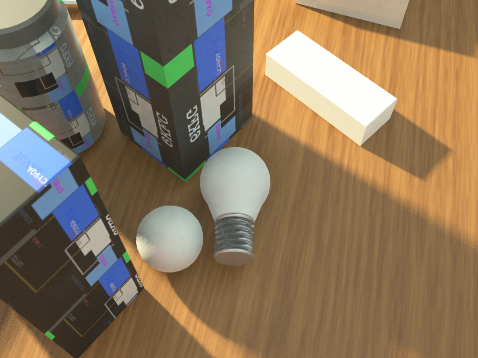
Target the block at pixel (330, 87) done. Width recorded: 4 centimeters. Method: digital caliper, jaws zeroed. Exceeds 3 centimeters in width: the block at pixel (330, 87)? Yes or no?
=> Yes
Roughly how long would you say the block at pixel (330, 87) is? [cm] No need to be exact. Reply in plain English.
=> The span of the block at pixel (330, 87) along its longest direction is 10 centimeters.
